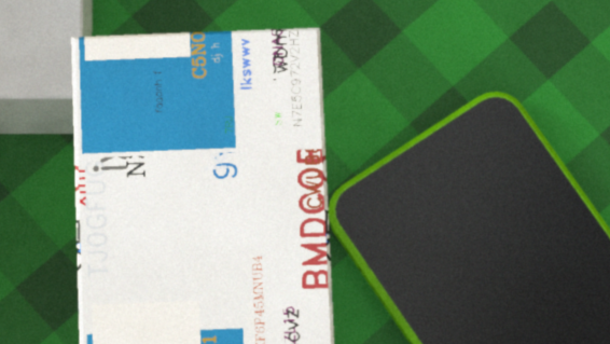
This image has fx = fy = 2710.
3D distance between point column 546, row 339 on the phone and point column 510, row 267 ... 2.4 centimetres
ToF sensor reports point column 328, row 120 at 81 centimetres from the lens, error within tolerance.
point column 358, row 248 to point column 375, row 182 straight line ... 2 centimetres
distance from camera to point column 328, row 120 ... 81 centimetres
